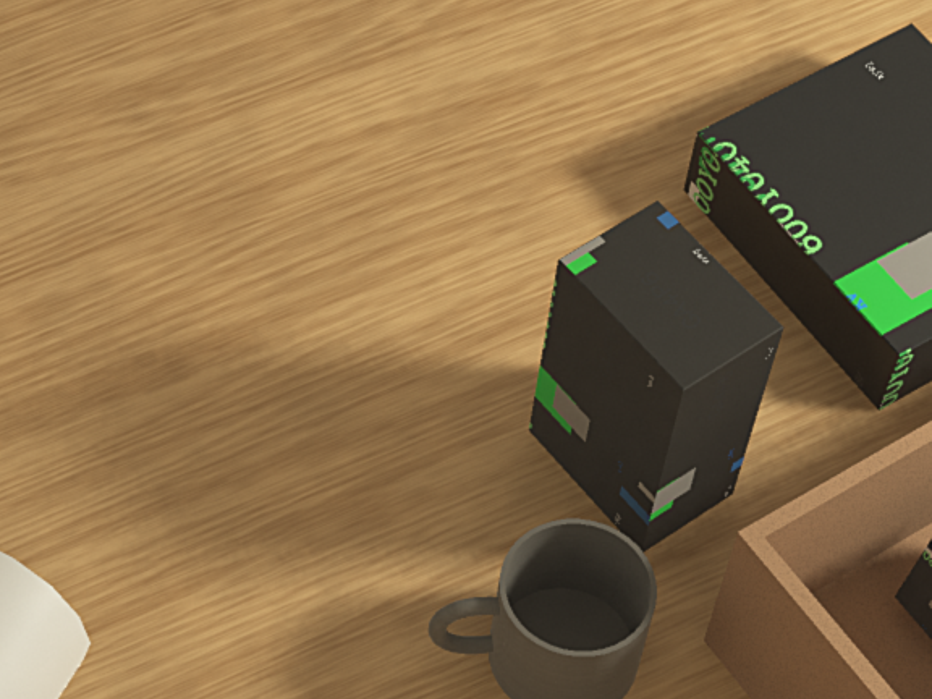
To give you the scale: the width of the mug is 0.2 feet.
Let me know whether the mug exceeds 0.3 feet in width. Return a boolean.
false
